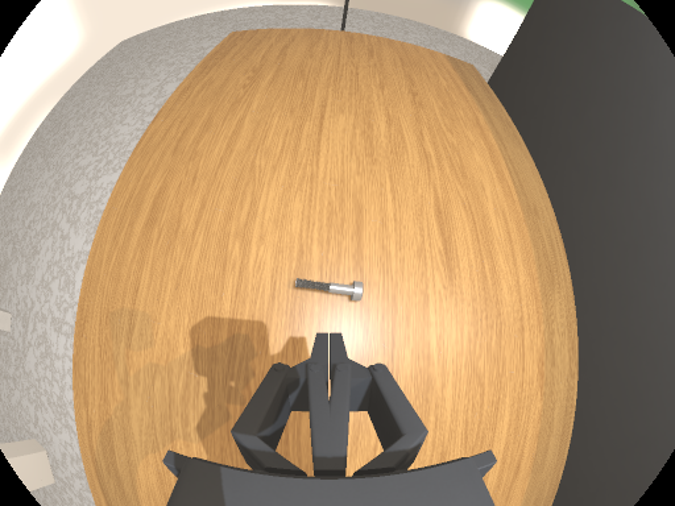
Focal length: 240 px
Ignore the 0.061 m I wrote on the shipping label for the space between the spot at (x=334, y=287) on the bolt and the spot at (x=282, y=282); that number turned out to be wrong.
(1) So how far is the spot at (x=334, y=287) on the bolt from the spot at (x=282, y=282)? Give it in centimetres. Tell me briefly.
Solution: Somewhere around 5.2 centimeters.
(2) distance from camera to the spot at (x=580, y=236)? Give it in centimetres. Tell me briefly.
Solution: Approximately 32 centimeters.
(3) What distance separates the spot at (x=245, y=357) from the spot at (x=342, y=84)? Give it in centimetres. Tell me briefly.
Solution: Looks like 44.6 centimeters.
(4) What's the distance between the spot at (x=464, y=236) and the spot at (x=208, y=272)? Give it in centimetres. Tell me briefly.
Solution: Close to 30.3 centimeters.
